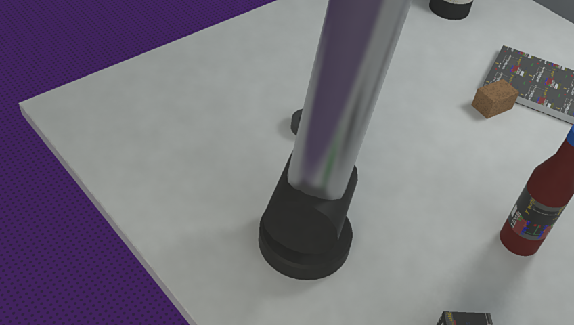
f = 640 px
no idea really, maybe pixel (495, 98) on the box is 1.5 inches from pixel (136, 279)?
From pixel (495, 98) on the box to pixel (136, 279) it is 40.9 inches.
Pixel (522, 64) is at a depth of 49 inches.
